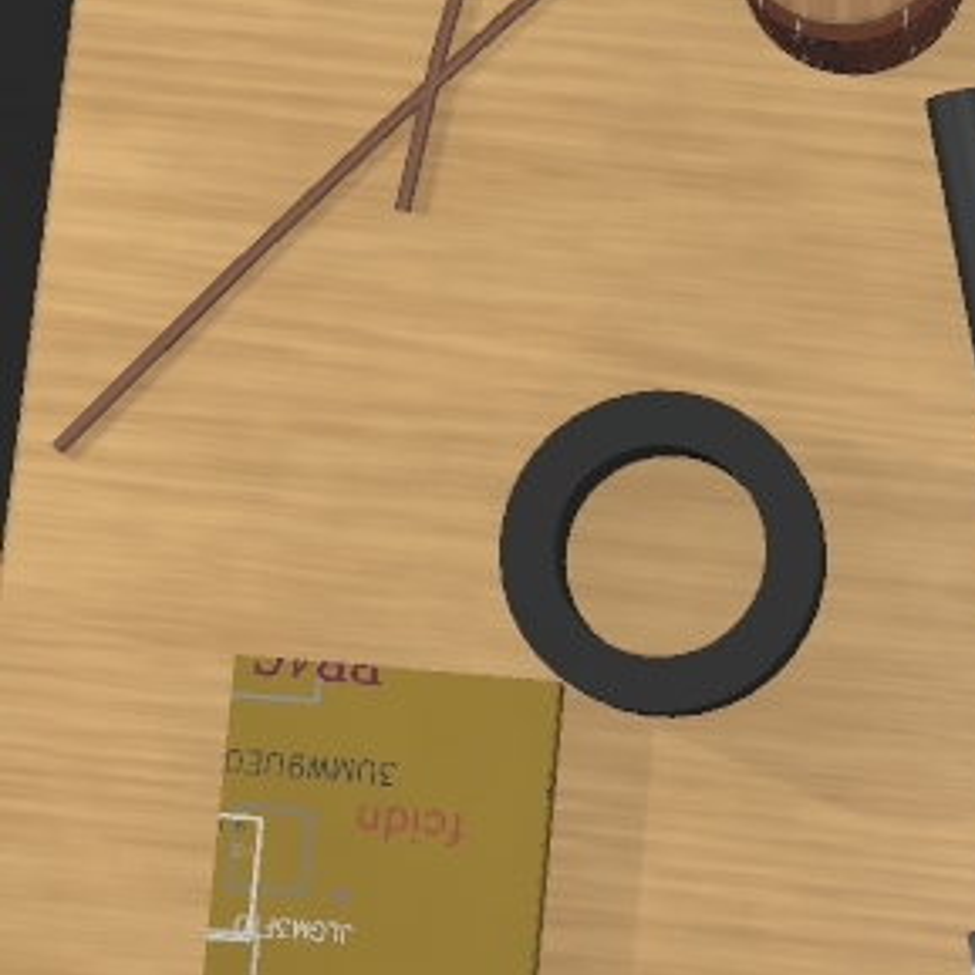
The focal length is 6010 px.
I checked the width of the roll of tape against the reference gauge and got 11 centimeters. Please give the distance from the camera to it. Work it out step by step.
Actual size ≈ 11.0 cm (from the question)
Edge pixels: (500, 554), (824, 554)
Apparent size = 824 - 500 = 324 px
Depth = focal length × actual size / apparent size = 6010 × 11.0 / 324 = 204.0 cm
